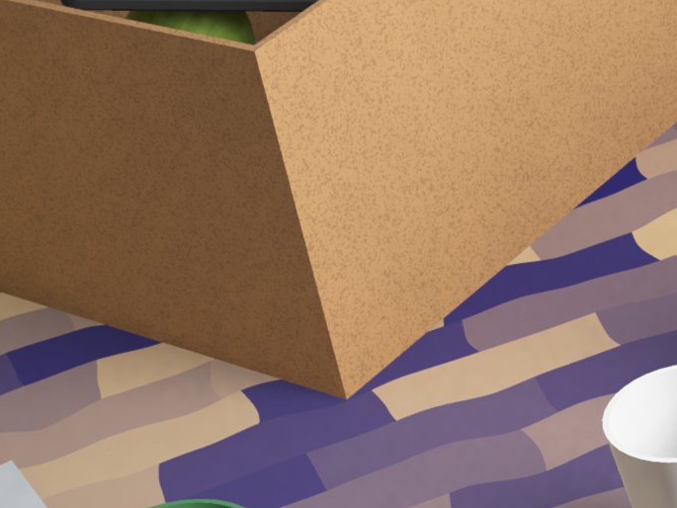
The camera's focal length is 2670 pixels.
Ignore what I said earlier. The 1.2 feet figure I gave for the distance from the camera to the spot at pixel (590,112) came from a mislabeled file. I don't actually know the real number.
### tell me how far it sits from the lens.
5.3 feet.

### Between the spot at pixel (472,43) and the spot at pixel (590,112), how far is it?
0.4 feet.

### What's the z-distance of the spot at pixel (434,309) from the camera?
5 feet.

